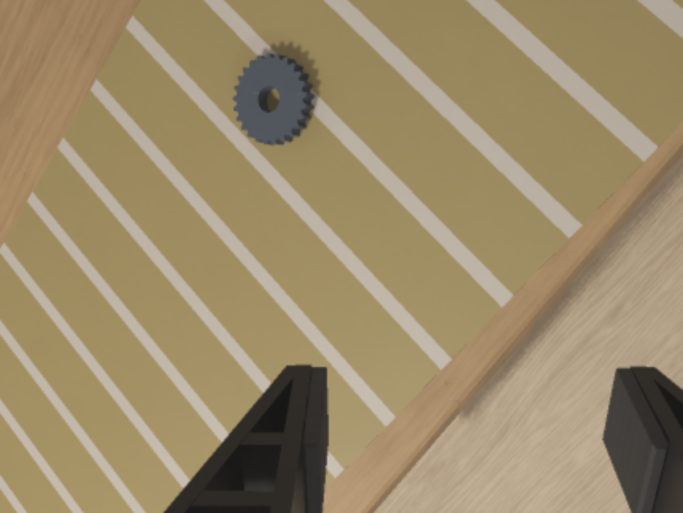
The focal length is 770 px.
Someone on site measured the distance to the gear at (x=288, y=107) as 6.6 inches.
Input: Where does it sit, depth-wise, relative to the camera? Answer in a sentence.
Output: The camera is separated from the gear at (x=288, y=107) by 6.6 inches.
